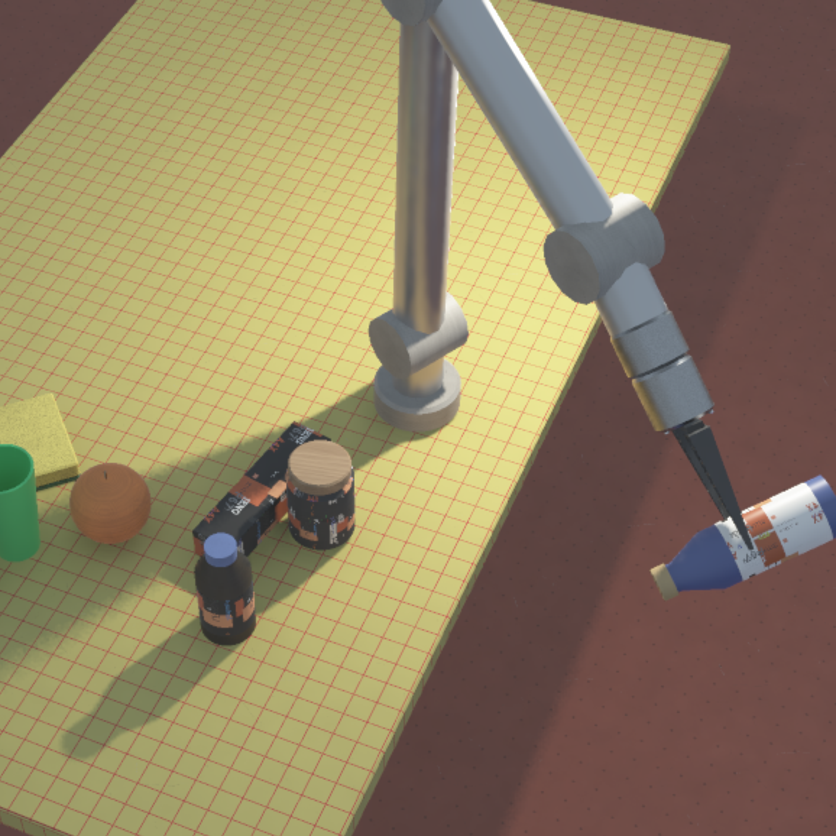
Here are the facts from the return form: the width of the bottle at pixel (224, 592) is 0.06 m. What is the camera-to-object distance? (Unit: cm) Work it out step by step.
Real size = 6.0 cm (as stated)
Endpoints: (197, 592), (252, 586)
Size in pixels = √((252 − 197)² + (592 − 586)²) = 55 px
Focal length ≈ 1840 px
Depth = focal length × real size ÷ size in pixels = 1840 × 6.0 ÷ 55 = 200.7 cm
